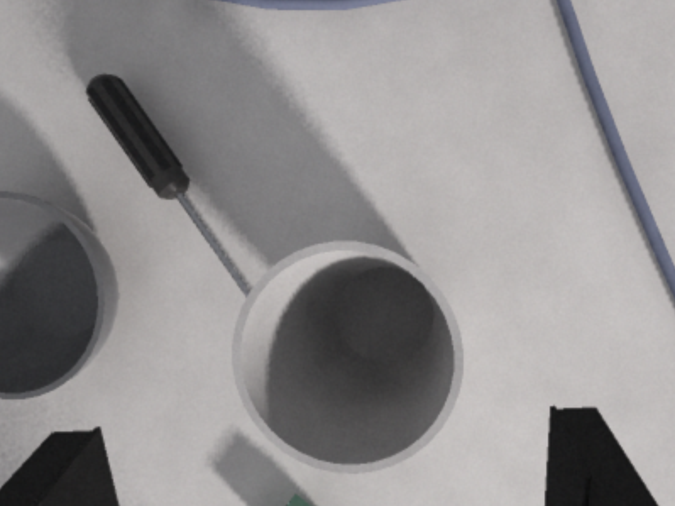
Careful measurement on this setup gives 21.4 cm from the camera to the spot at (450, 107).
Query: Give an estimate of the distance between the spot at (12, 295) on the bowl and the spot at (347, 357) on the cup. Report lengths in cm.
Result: 14.1 cm
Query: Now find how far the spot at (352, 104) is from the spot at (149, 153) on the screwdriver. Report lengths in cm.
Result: 7.7 cm
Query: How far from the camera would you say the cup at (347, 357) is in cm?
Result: 21.3 cm
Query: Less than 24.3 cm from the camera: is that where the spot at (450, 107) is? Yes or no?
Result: yes
